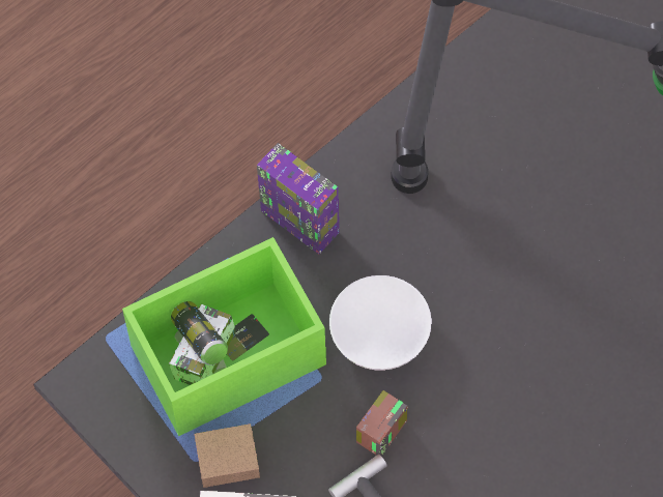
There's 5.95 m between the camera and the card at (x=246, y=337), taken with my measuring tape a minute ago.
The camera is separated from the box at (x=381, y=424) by 5.74 m.
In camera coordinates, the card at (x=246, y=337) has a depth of 5.95 m.
